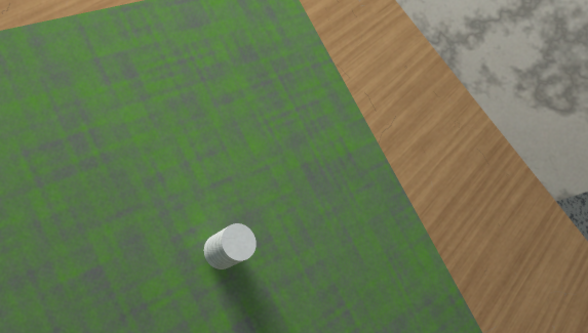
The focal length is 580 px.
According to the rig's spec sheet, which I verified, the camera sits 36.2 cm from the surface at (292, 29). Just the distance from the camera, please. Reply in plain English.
The surface at (292, 29) is at a depth of 36.2 cm.

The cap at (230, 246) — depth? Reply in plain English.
The cap at (230, 246) is at a depth of 26.8 cm.

